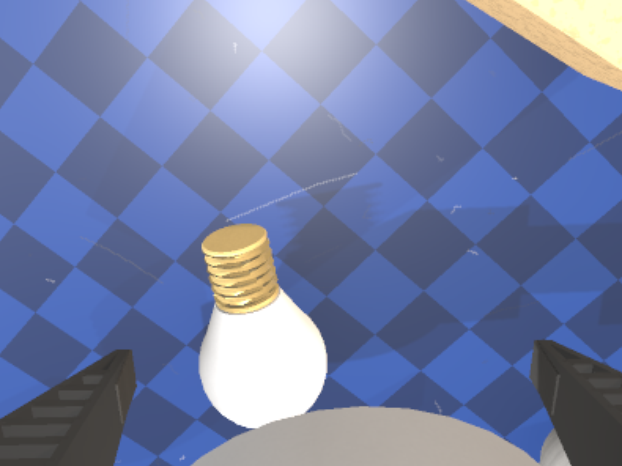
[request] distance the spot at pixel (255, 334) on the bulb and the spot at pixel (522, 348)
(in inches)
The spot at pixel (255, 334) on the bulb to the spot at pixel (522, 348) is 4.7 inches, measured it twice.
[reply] 4.7 inches
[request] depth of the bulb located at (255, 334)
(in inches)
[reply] 8.2 inches
